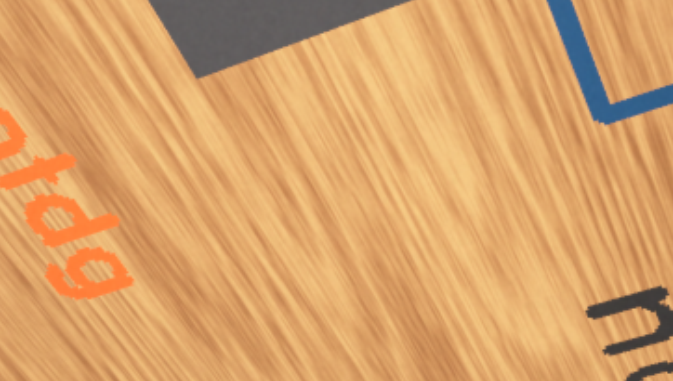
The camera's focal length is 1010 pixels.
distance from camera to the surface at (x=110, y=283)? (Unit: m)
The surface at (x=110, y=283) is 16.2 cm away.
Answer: 0.162m, as you mentioned.
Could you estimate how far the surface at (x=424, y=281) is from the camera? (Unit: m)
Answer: That's 0.154m.
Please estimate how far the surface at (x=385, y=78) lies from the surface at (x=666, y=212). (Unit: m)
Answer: Straight line: 0.045m.
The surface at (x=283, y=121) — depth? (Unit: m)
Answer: The depth is 0.141m.
